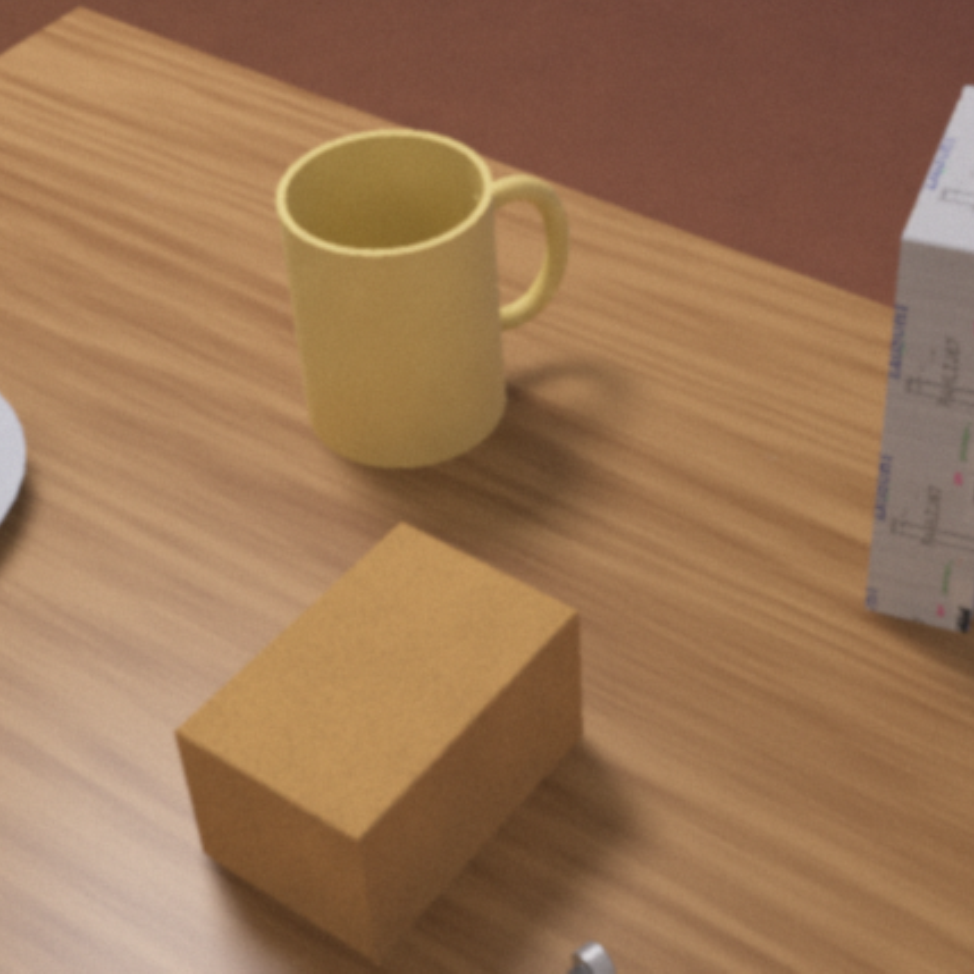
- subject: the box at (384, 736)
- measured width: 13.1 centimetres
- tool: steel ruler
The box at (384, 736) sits 63 centimetres from the camera.
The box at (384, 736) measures 13.1 centimetres across.
